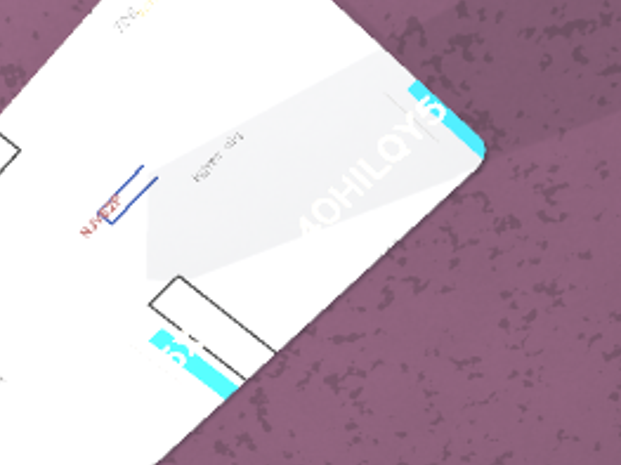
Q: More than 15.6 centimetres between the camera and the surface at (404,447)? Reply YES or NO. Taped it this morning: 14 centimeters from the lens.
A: NO.
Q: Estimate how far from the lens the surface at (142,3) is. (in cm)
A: 10.8 centimetres.
